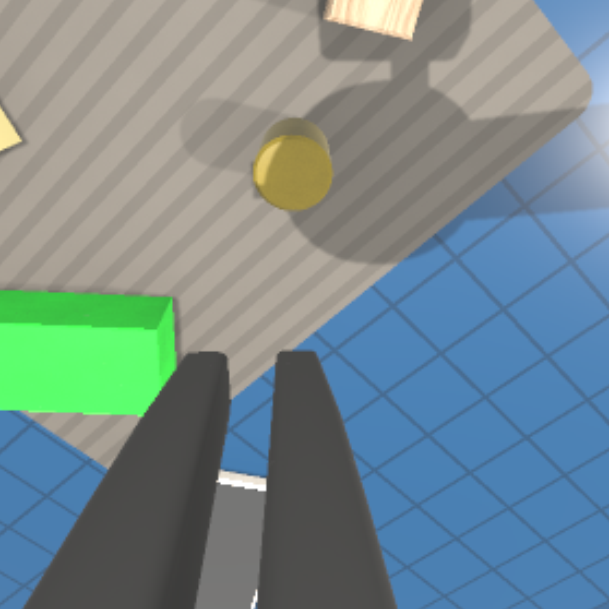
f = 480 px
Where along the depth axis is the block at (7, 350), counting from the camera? 23.4 centimeters.
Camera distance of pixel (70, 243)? 23.5 centimeters.
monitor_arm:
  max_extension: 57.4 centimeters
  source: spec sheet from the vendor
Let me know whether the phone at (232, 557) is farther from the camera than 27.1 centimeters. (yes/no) Yes.
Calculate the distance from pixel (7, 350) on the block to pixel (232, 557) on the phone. 20.2 centimeters.
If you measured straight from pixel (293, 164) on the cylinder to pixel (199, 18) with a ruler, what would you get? 7.5 centimeters.
